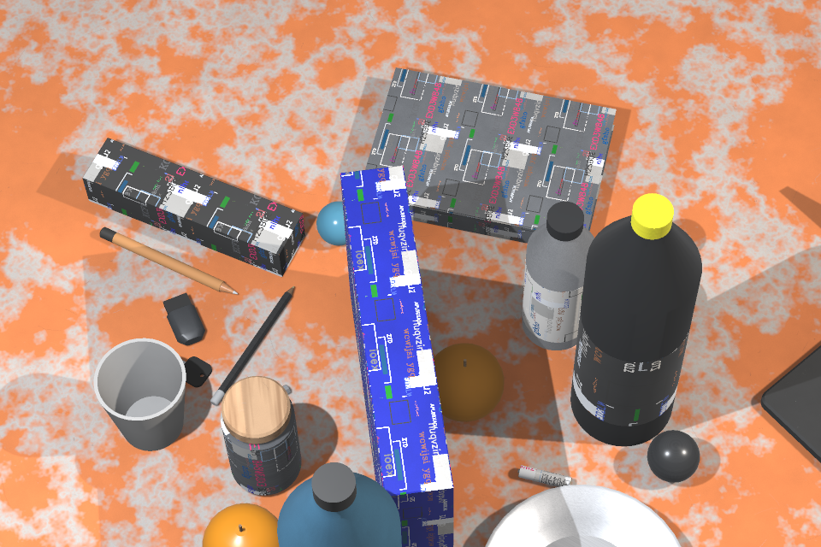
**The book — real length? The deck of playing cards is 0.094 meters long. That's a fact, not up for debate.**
0.21 meters

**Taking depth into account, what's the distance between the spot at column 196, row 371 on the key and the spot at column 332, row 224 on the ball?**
0.18 meters

